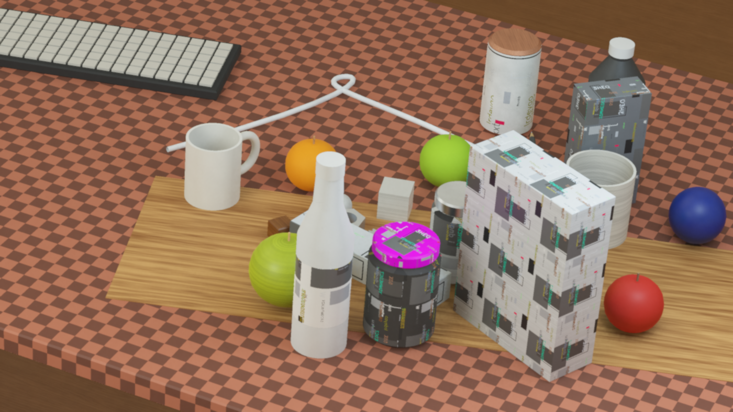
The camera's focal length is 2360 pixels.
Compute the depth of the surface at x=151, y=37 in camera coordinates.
305 cm
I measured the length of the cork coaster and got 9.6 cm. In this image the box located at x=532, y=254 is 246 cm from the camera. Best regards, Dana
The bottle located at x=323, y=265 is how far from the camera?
245 cm
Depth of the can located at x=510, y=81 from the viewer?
288 cm
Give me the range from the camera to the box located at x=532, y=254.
246 cm
